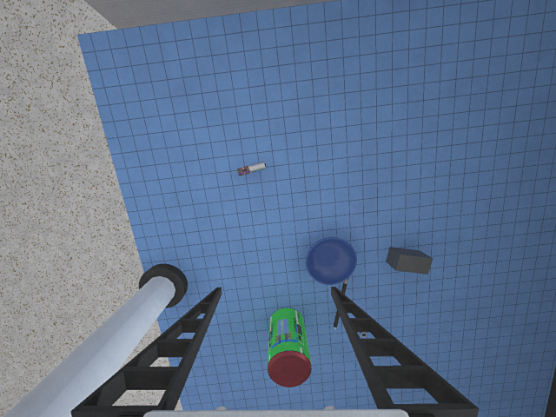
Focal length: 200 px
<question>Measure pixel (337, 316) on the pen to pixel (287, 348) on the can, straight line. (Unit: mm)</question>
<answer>Around 147 millimeters.</answer>
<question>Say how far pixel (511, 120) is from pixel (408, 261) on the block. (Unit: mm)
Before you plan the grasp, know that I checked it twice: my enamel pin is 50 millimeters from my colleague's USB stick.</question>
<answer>304 millimeters or so.</answer>
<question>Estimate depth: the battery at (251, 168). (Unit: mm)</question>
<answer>The depth is 359 millimeters.</answer>
